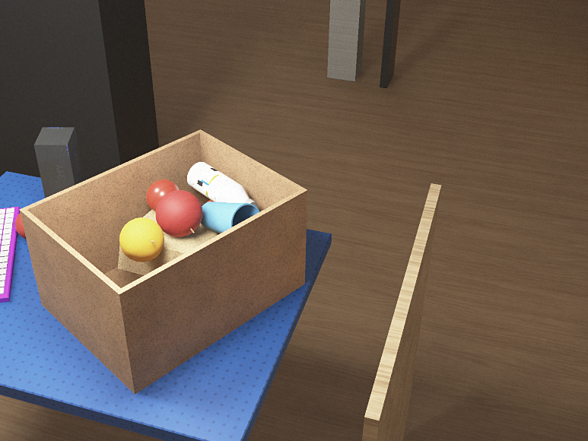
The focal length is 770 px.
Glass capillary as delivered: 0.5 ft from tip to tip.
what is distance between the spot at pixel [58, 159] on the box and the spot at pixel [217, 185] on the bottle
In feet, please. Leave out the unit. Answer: 1.1
